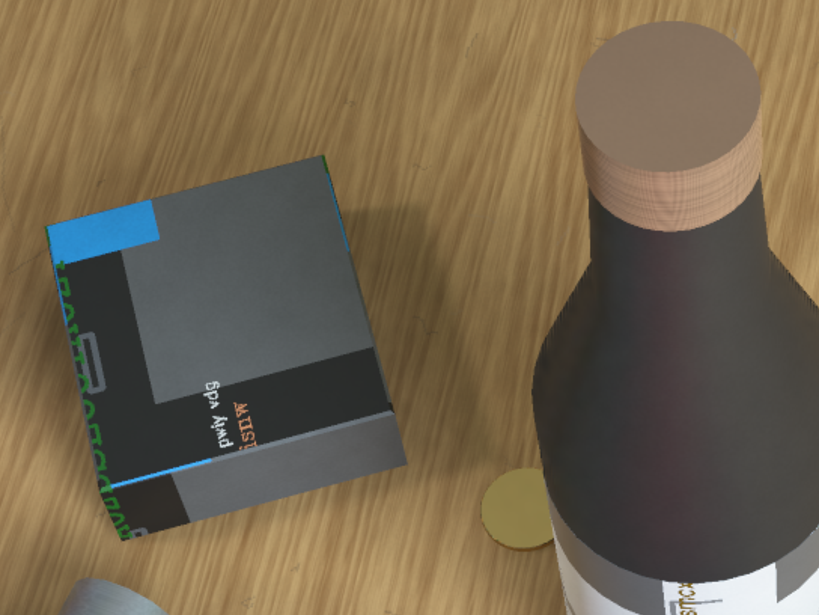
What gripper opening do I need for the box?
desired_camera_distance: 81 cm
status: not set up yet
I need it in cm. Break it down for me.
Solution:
Distance ≈ 68.7 cm
Endpoints: (77, 385), (365, 308)
Span in the image = √((365 - 77)² + (385 - 308)²) = 298 px
Focal length ≈ 2890 px
Actual span = distance · span in the image / focal length = 68.7 · 298 / 2890 = 7.1 cm
